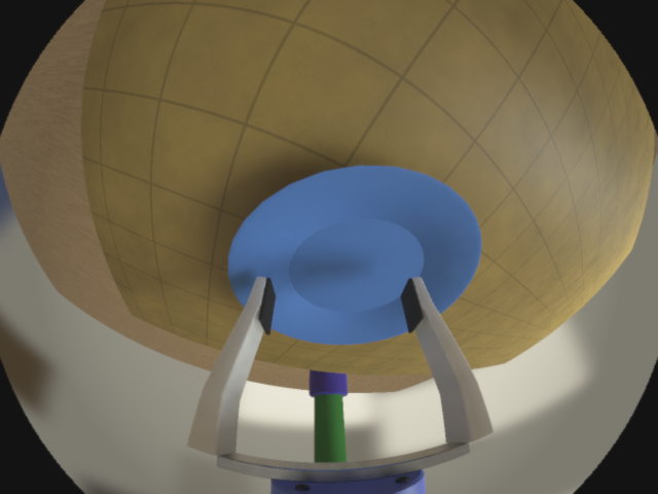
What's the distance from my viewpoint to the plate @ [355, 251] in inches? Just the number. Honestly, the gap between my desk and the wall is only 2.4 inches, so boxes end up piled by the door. 5.2
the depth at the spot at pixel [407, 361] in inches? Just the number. 12.3
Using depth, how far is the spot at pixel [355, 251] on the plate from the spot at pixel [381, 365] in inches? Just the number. 10.9
